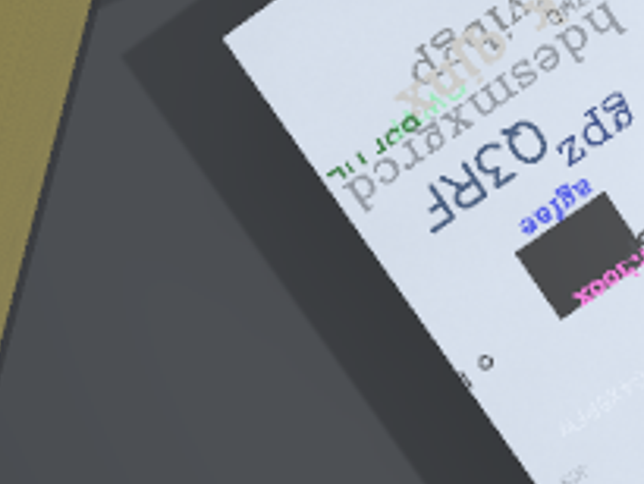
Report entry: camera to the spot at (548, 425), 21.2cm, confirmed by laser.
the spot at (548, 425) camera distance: 21.2cm
